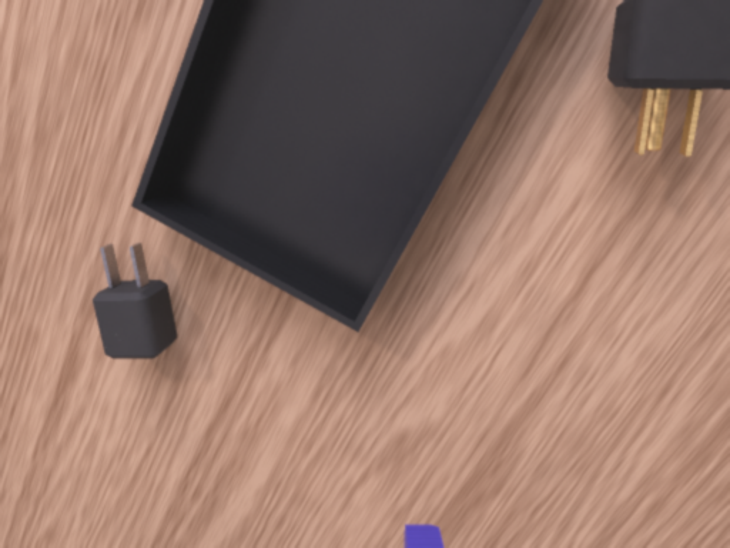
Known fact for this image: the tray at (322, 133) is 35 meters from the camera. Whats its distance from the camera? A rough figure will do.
I think there's been a mix-up: it looks like 0.22 meters, not 35 meters.
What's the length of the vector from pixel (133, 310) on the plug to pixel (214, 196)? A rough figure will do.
0.05 meters
